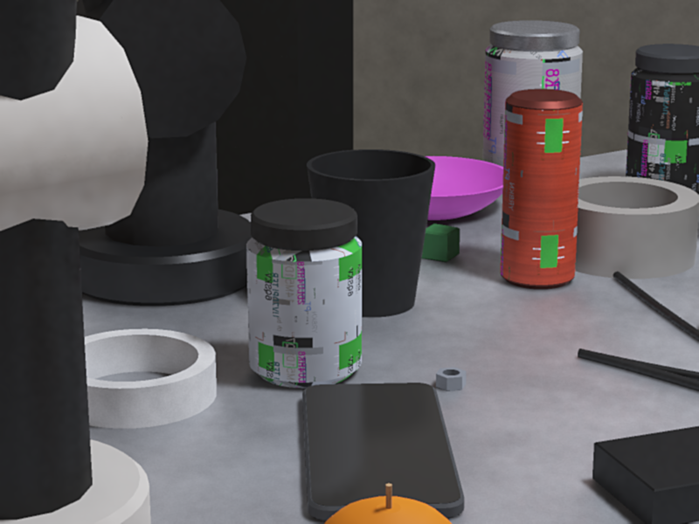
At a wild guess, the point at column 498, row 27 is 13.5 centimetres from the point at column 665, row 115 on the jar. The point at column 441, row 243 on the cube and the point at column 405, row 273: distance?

It comes to 12.1 centimetres.

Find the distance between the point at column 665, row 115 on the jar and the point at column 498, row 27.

approx 17.2 centimetres

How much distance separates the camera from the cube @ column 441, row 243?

It's about 115.2 centimetres away.

